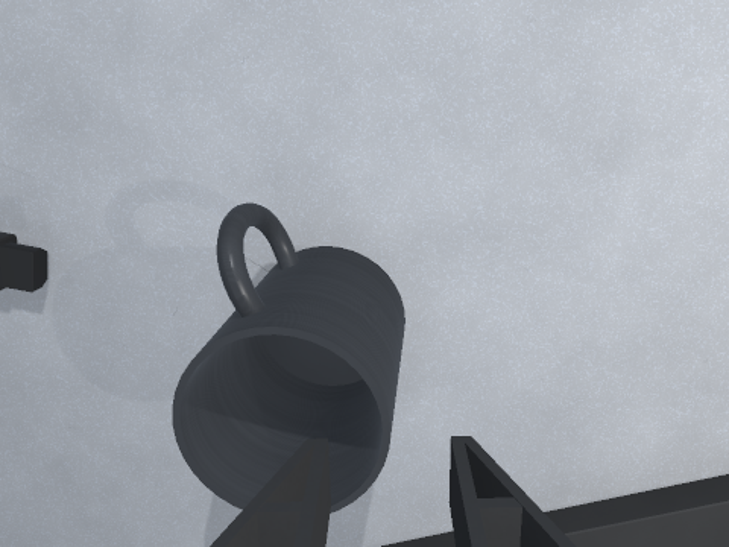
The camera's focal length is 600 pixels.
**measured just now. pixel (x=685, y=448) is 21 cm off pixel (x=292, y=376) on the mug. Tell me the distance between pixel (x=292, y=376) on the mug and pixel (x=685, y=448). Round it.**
21 cm

